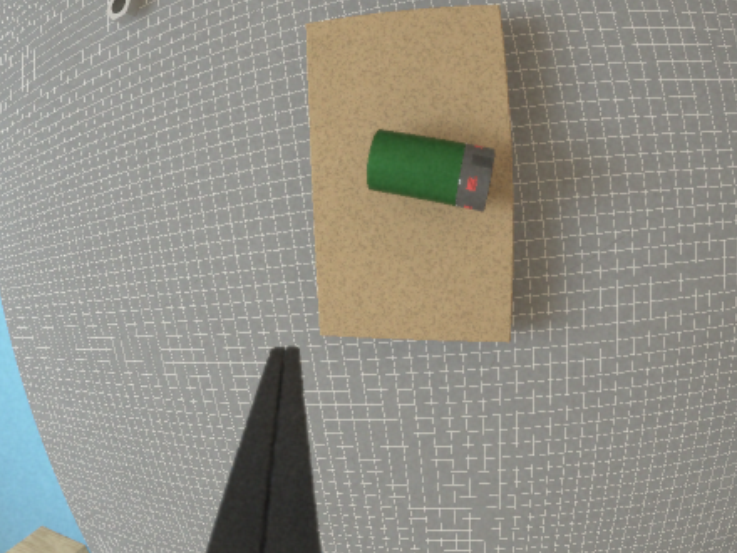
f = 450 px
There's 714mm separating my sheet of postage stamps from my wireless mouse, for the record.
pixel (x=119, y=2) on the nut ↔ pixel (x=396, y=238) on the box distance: 306mm
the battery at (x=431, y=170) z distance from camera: 213mm
